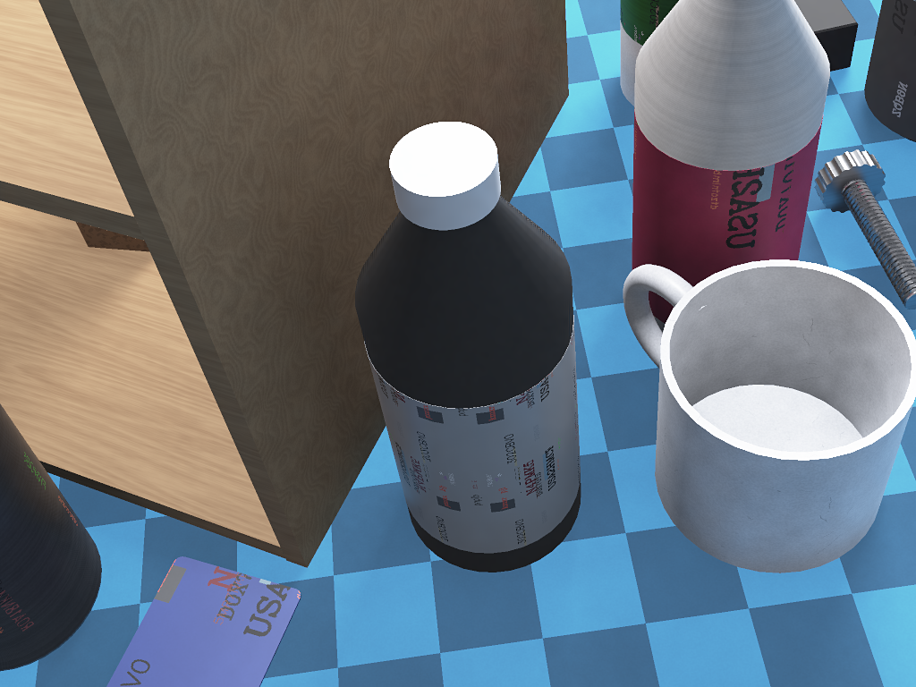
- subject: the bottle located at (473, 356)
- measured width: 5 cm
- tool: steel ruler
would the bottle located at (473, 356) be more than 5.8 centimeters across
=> no
